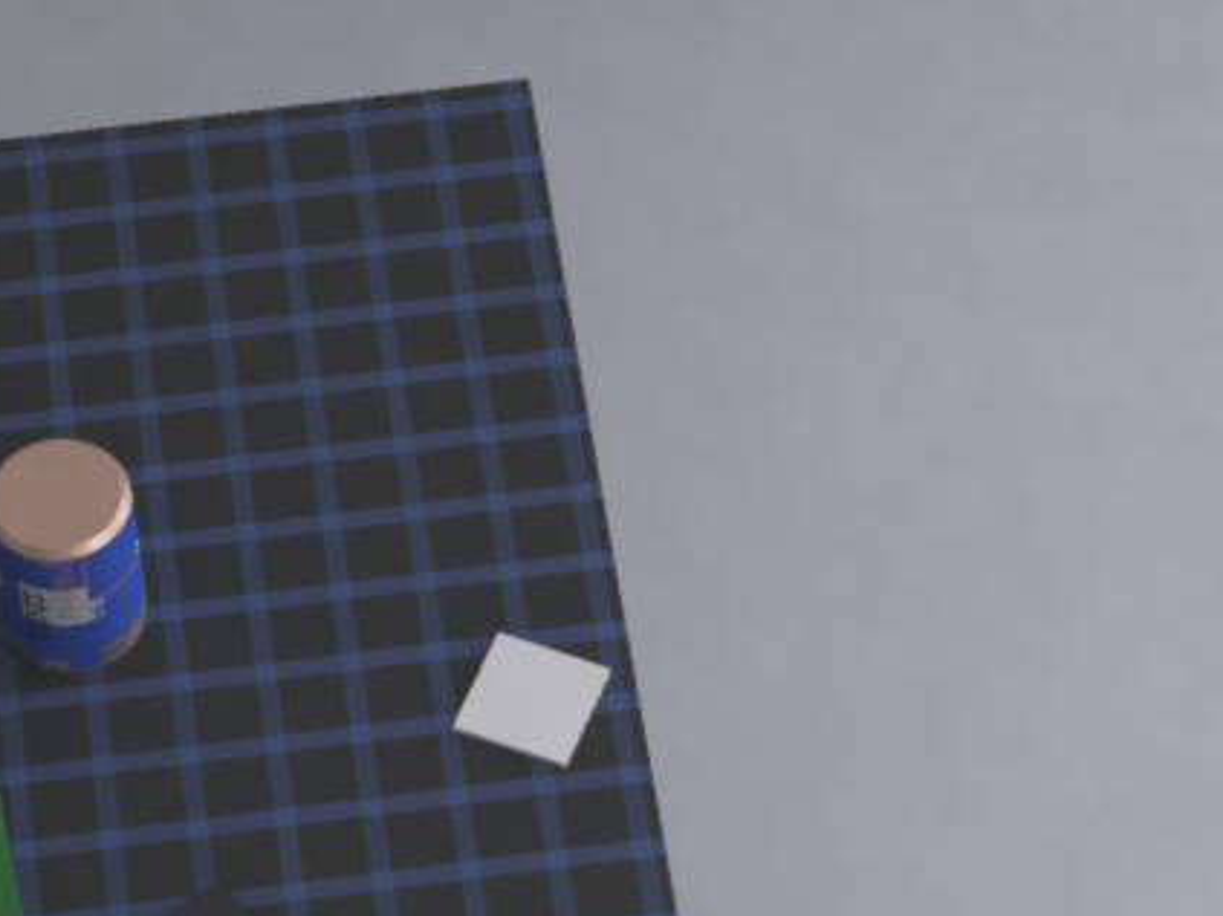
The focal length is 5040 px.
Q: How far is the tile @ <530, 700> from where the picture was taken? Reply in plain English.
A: It's about 8.5 ft away.
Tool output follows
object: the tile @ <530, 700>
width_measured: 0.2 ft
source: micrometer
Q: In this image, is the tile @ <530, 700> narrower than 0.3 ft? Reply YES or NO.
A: YES.
